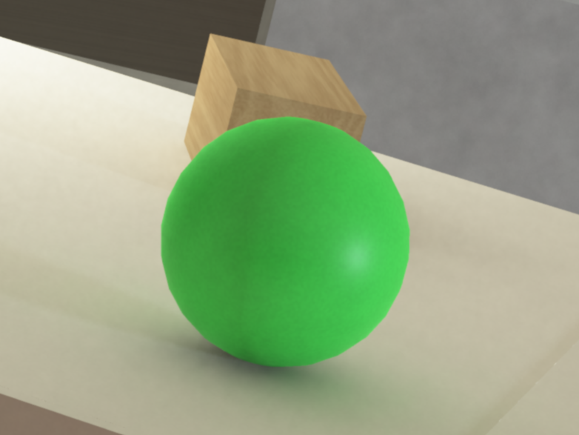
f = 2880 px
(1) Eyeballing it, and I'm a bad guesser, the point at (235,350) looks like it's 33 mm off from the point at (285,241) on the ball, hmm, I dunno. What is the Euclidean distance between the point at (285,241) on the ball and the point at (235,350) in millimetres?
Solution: 28 mm
